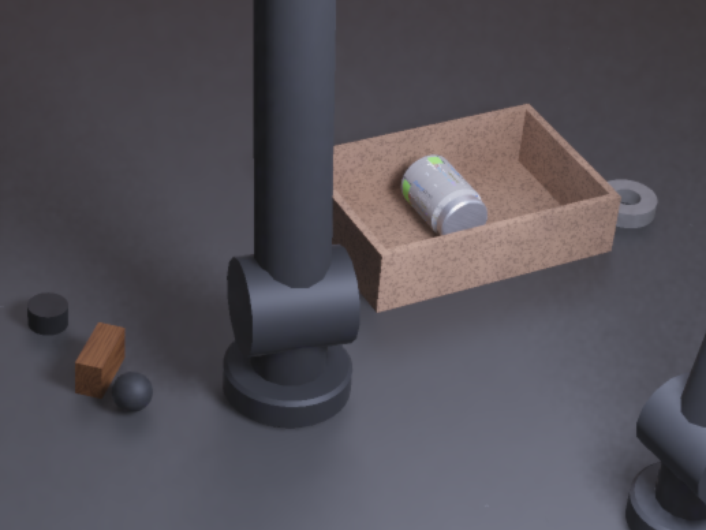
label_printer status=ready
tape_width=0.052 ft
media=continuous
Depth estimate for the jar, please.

roughly 7.6 ft

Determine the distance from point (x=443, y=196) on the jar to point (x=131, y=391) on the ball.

roughly 1.5 ft

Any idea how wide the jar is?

roughly 0.2 ft

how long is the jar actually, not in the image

roughly 0.3 ft

